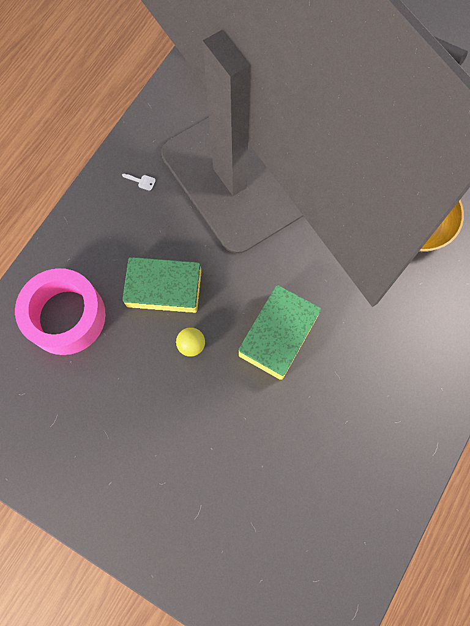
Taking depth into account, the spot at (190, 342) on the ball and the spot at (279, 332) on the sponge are 120 mm apart.
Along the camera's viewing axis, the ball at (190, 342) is 780 mm out.
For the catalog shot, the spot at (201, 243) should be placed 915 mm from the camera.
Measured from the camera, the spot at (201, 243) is 861 mm away.
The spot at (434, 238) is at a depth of 852 mm.
